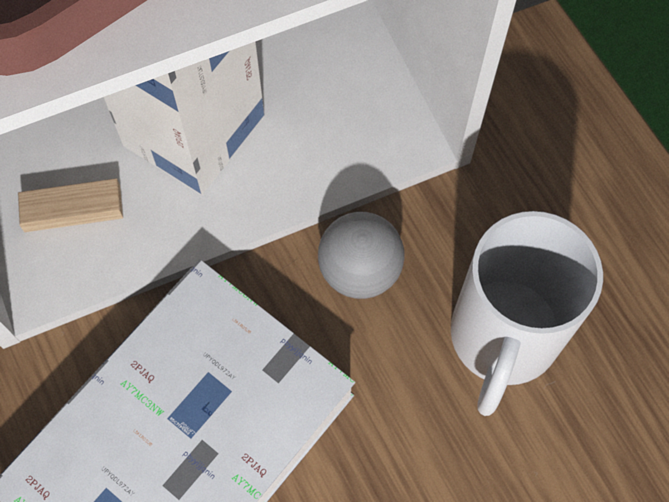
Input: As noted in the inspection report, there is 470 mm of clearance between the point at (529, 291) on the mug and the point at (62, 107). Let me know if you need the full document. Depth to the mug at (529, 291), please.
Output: approximately 927 mm
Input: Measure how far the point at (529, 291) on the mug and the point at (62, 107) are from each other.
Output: 470 mm
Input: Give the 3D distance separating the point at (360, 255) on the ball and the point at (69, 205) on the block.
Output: approximately 268 mm
